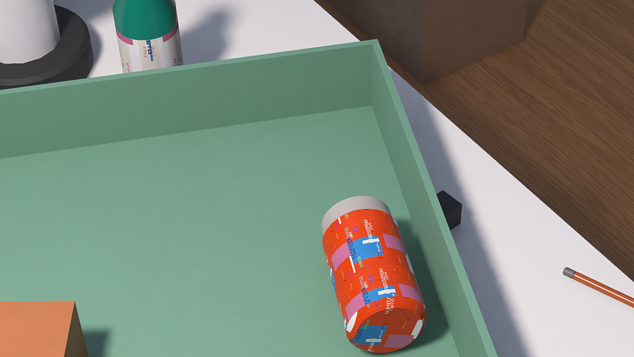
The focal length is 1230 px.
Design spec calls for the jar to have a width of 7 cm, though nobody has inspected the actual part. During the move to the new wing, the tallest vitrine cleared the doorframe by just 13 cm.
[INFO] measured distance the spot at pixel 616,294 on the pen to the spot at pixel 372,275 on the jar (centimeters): 20.7
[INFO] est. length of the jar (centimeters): 12.8
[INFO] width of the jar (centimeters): 6.2
